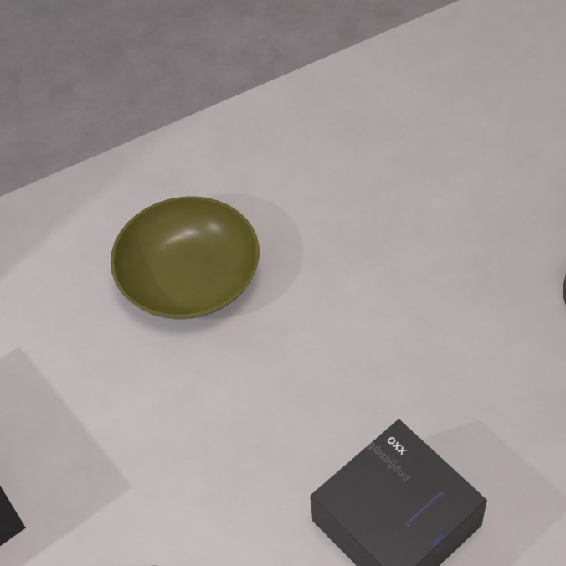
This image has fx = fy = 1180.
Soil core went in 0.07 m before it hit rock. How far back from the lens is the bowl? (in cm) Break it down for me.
Physical span ≈ 12.5 cm
Edge pixels: (110, 263), (259, 252)
Span in pixels = √((259 - 110)² + (263 - 252)²) = 149 px
Distance from the camera = focal length · physical span / span in pixels = 1180 · 12.5 / 149 = 99.0 cm
